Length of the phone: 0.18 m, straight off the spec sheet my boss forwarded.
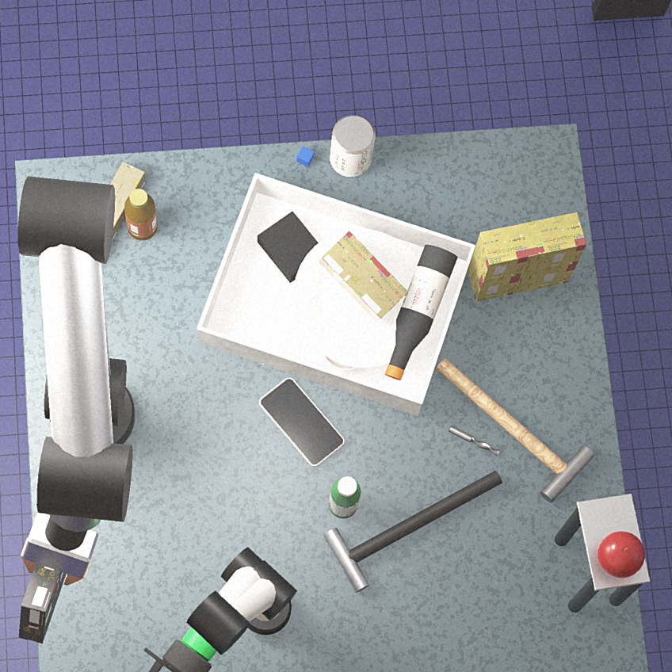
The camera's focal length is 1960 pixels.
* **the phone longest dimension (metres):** 0.18
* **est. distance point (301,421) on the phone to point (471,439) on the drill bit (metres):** 0.35
